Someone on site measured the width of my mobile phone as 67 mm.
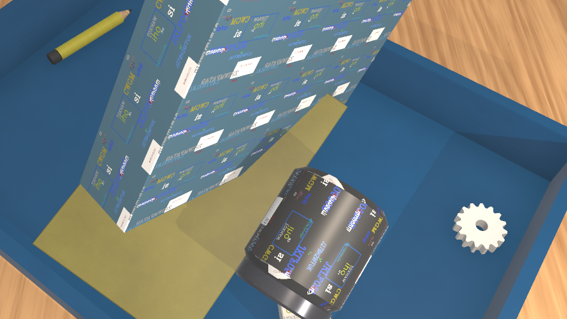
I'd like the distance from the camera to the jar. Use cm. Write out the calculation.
True size ~ 8.4 cm
Edges: (266, 215), (360, 274)
Size in the image = sqrt((360 - 266)**2 + (274 - 215)**2) = 111 px
Focal length ~ 570 px
Distance = focal length * true size / size in the image = 570 * 8.4 / 111 = 43.1 cm
